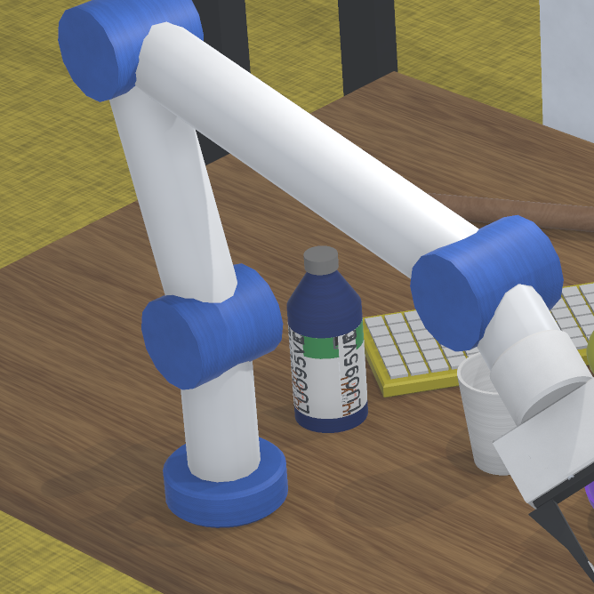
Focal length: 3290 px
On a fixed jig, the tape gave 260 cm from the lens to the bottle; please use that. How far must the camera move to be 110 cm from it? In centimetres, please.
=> 150 cm
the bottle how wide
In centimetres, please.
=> 6 cm
